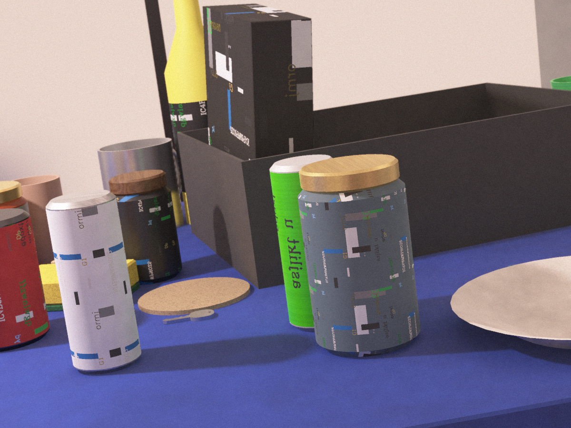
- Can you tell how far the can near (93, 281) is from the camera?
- 0.806 m
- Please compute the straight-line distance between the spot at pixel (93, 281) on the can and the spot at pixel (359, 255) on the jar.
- 0.199 m
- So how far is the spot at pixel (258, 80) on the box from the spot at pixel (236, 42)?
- 0.063 m
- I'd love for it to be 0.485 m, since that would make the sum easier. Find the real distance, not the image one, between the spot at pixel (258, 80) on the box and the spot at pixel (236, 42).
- 0.063 m
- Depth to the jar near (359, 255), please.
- 0.766 m
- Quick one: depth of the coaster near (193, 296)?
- 0.993 m
